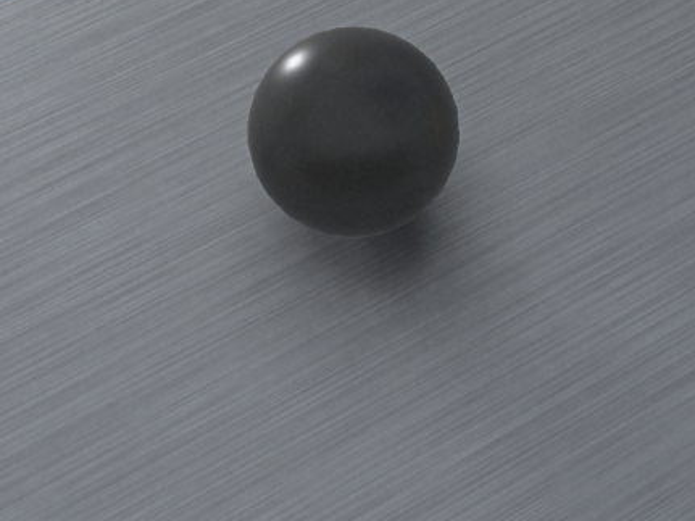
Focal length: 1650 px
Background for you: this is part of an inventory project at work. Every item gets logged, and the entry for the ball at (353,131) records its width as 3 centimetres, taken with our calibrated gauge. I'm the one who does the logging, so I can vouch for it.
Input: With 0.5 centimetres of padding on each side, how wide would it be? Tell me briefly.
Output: That comes to 4 centimetres.
